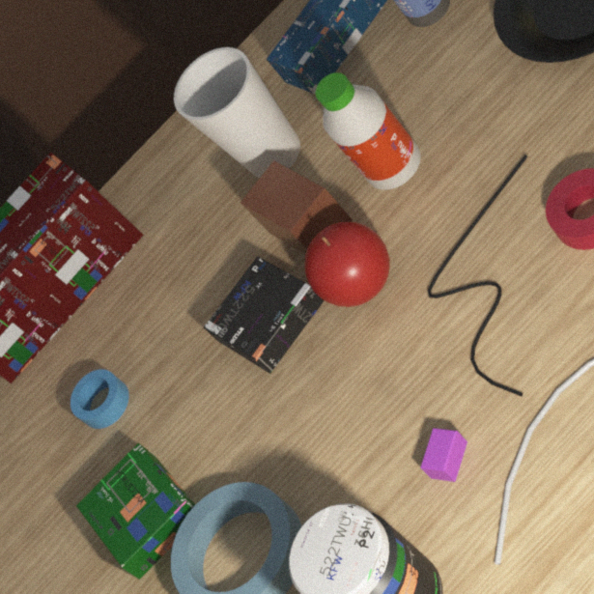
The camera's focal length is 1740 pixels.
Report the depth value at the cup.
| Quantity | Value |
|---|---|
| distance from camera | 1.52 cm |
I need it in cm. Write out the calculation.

1.52 cm can't be right, so I'll go by the picture.
True size ~ 6.6 cm
Endpoints: (207, 136), (271, 95)
Size in pixels = sqrt((271 - 207)**2 + (136 - 95)**2) = 76 px
Distance = focal length * true size / size in pixels = 1740 * 6.6 / 76 = 151.1 cm
